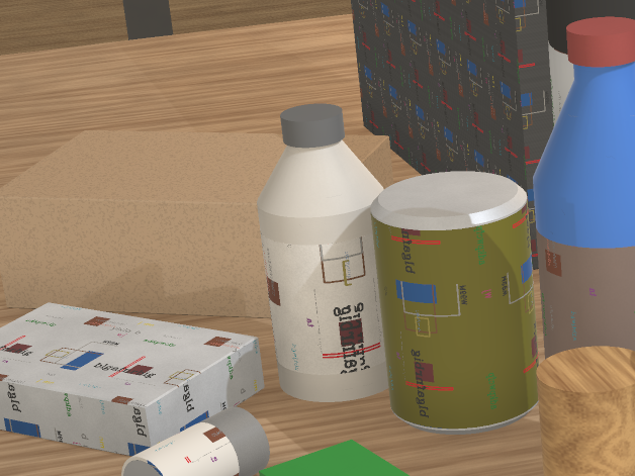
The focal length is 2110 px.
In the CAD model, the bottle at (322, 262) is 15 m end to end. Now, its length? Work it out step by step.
15 m can't be right, so I'll go by the picture.
Distance ≈ 103.5 cm
Opposite edges: (318, 104), (324, 401)
Span in pixels = sqrt((324 - 318)^2 + (401 - 104)^2) = 297 px
Actual span = distance * span in pixels / focal length = 103.5 * 297 / 2110 = 14.6 cm
